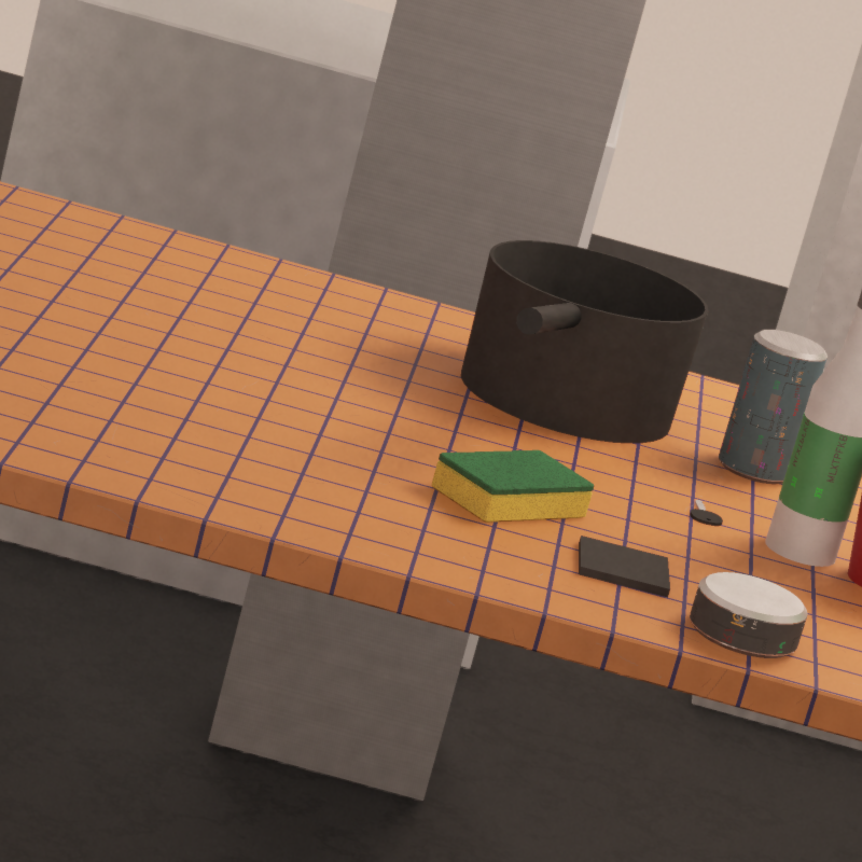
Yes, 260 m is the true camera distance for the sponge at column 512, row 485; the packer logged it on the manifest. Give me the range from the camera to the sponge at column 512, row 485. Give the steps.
260 m can't be right, so I'll go by the picture.
Actual size ≈ 12.9 cm
Edge pixels: (434, 488), (593, 483)
Size in the image = sqrt((593 - 434)^2 + (488 - 483)^2) = 159 px
Focal length ≈ 3290 px
Depth = focal length * actual size / size in the image = 3290 * 12.9 / 159 = 266.9 cm
